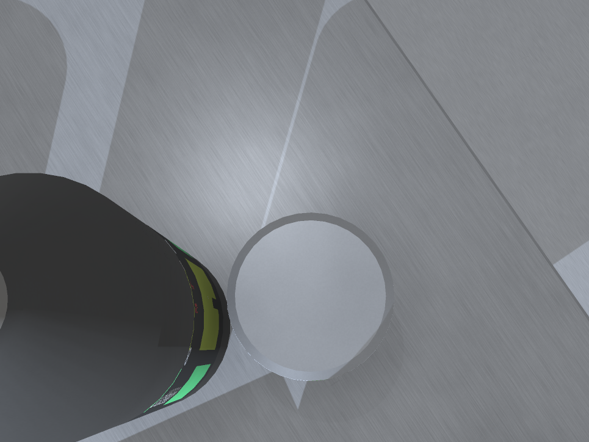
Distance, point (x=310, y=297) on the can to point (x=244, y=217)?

12.6cm

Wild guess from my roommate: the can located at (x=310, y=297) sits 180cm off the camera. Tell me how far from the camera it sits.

43.3cm

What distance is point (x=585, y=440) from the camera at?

52.9cm

